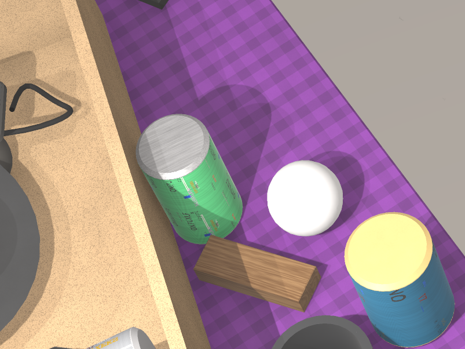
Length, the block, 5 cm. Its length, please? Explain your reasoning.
True size ~ 5.0 cm (given)
So the length is 5.0 cm.
